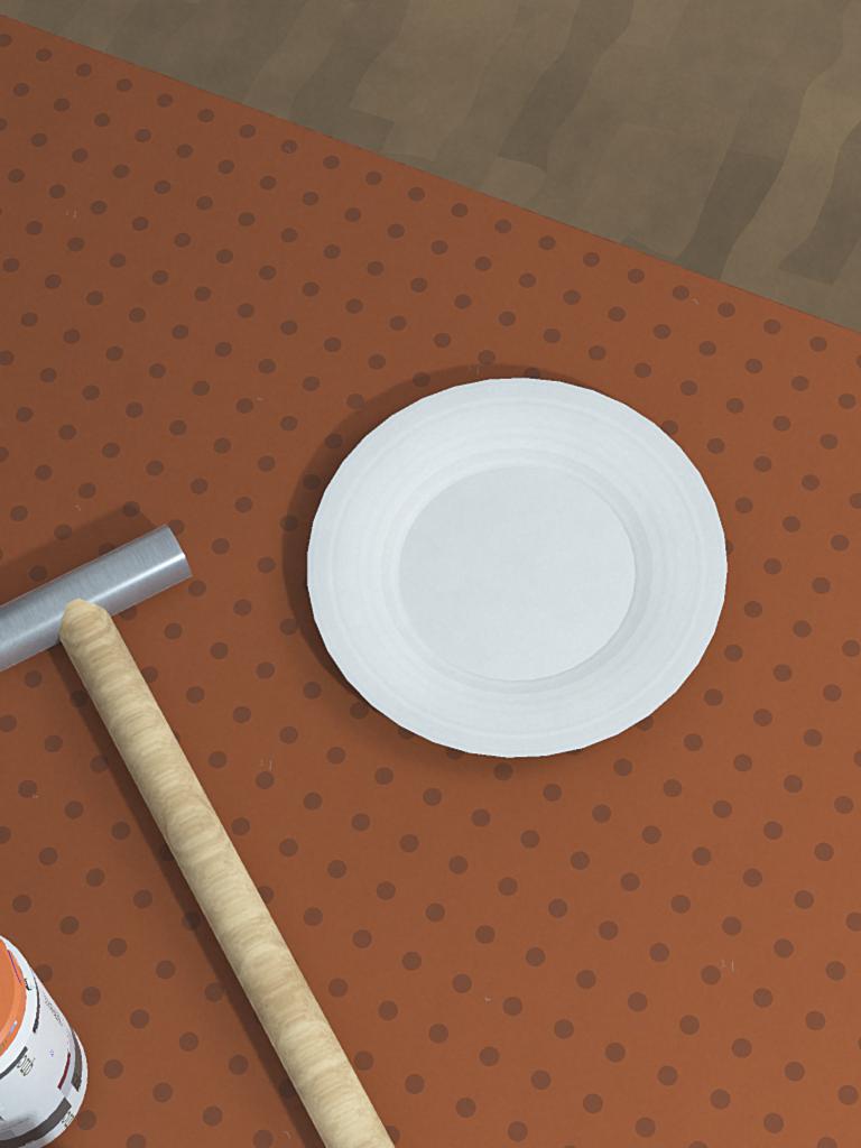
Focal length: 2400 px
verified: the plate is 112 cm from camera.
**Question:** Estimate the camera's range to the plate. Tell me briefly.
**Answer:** The depth is 112 cm.

